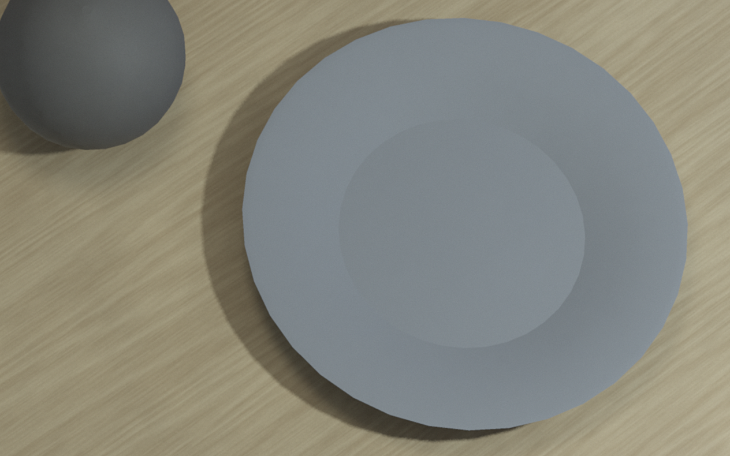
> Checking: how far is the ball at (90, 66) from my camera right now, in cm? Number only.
82
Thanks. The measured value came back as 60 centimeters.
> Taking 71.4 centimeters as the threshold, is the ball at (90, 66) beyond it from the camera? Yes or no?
No
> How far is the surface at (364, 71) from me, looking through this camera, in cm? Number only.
64.3
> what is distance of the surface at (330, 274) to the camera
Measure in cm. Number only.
62.6
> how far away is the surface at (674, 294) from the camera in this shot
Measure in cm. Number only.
62.2
